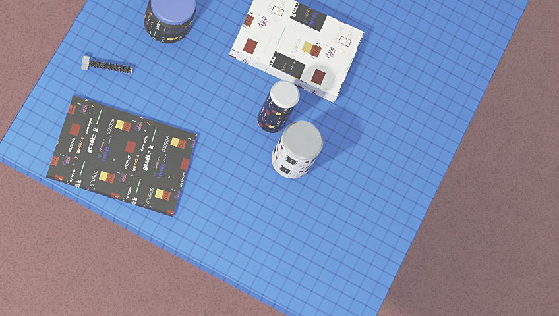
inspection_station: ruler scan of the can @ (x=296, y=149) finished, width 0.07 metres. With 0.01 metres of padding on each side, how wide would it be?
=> 0.09 metres.
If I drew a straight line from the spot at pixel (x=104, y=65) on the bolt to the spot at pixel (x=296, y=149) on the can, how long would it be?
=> Approximately 0.38 metres.
